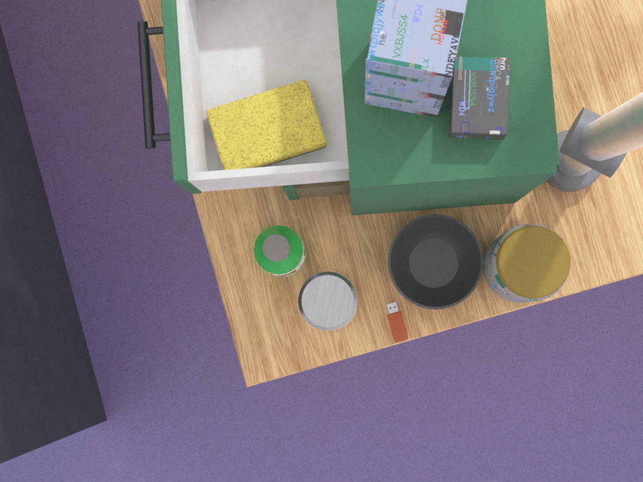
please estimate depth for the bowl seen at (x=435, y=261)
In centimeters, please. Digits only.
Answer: 141.1
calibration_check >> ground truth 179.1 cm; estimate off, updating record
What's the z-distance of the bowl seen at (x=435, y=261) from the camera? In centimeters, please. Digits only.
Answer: 179.1
